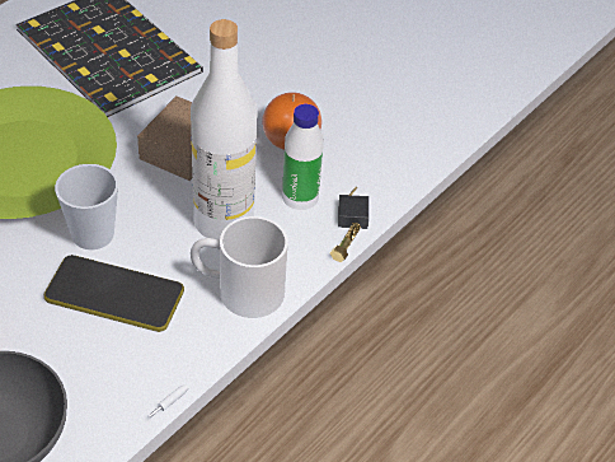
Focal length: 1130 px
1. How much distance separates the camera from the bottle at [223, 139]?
About 1.27 m.
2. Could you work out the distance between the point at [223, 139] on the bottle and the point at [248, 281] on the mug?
Estimated: 0.16 m.
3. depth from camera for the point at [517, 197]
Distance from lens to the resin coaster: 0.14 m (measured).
2.32 m, roughly.
